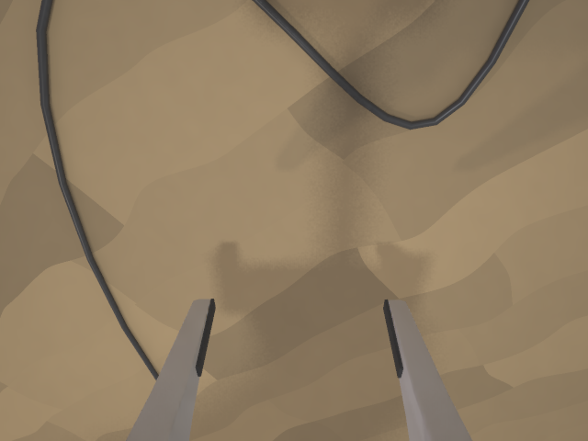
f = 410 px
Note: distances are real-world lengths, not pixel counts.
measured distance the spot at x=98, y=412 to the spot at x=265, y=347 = 0.149 m
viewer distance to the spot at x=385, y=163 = 0.172 m
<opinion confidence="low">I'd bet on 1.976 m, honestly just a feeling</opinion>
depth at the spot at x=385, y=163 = 0.172 m
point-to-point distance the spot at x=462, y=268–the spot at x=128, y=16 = 0.185 m
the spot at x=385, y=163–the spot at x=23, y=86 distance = 0.146 m
